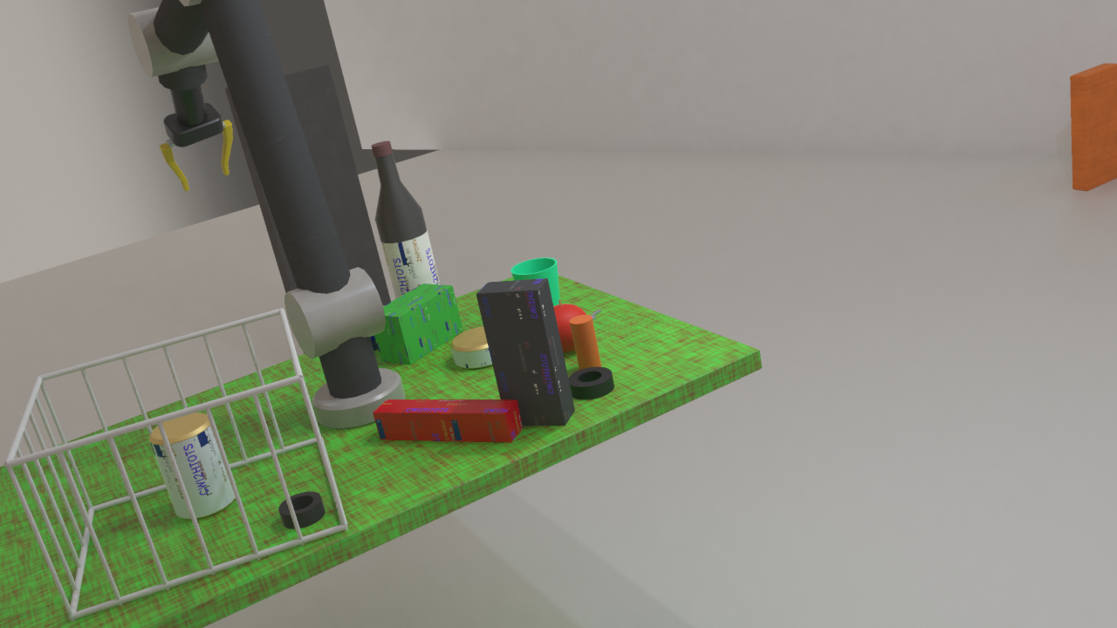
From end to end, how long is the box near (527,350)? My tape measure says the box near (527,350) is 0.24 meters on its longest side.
The overall length of the box near (527,350) works out to 0.24 meters.
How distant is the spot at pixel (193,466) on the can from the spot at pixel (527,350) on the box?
The 3D distance between the spot at pixel (527,350) on the box and the spot at pixel (193,466) on the can comes to 0.53 meters.
